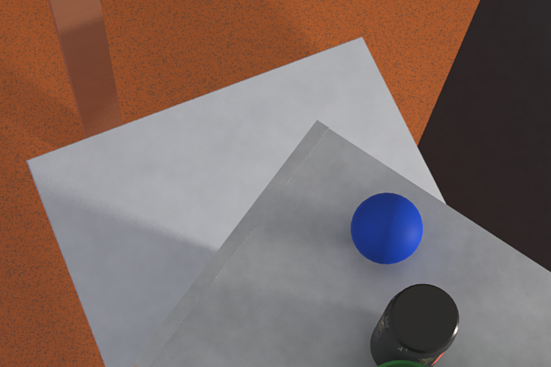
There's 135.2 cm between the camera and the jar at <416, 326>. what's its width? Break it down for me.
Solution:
Distance = 135.2 cm (as stated)
Endpoints: (383, 312), (447, 348)
Apparent size = sqrt((447 - 383)**2 + (348 - 312)**2) = 73 px
Focal length ~ 1140 px
True size = distance * apparent size / focal length = 135.2 * 73 / 1140 = 8.7 cm
